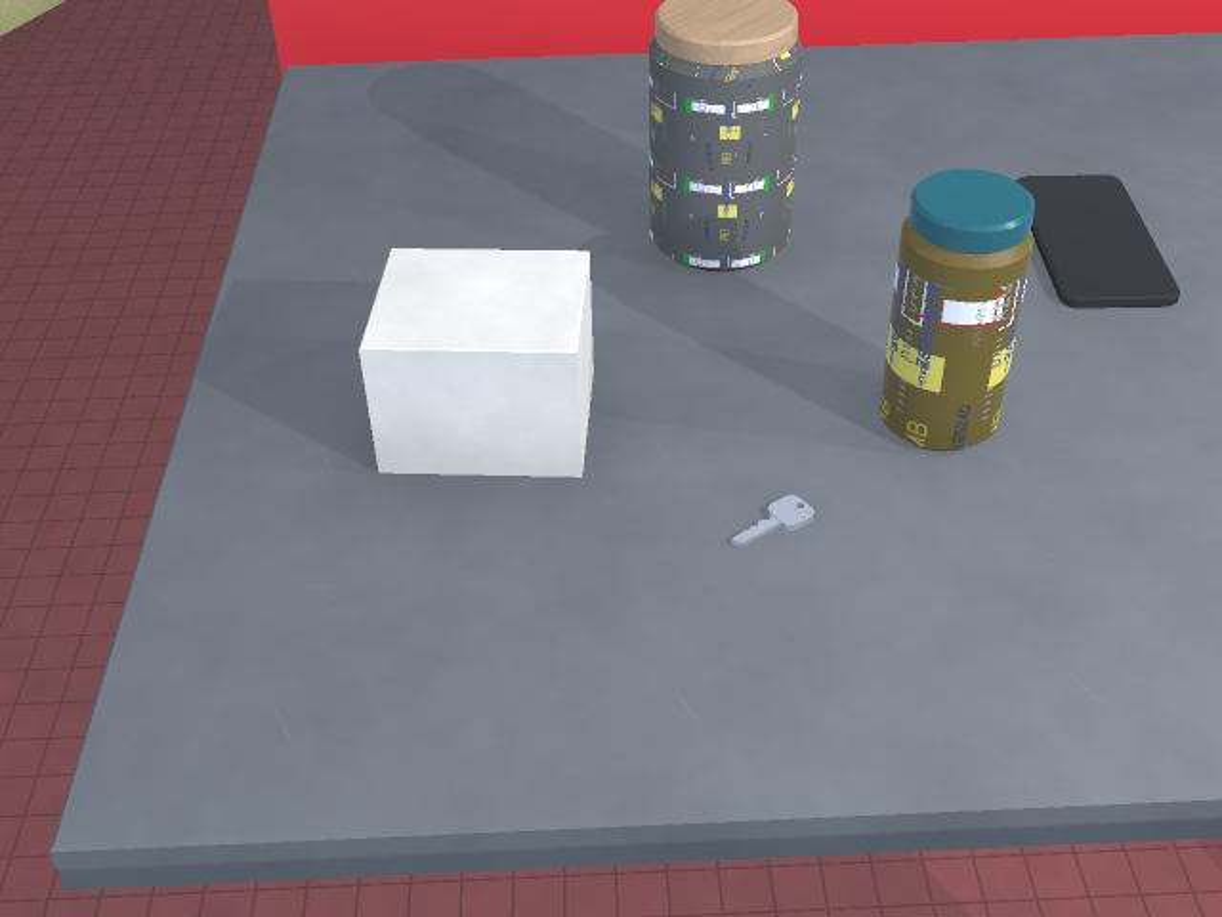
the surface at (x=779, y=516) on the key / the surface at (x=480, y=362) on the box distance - 16 centimetres
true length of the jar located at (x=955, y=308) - 14 centimetres
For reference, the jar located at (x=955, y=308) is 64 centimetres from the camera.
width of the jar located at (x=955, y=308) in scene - 6 centimetres
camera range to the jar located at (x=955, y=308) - 64 centimetres
